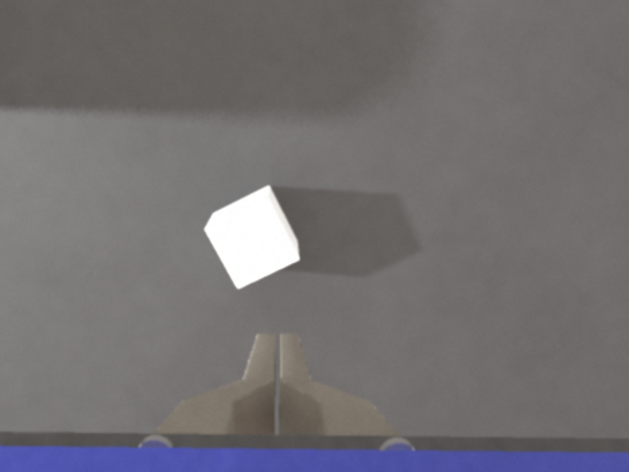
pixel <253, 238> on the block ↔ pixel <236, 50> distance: 8.6 centimeters
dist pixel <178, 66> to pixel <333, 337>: 15.5 centimeters
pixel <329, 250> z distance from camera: 25.9 centimeters
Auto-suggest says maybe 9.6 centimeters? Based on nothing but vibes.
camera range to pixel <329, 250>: 25.9 centimeters
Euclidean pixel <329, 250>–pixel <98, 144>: 12.3 centimeters
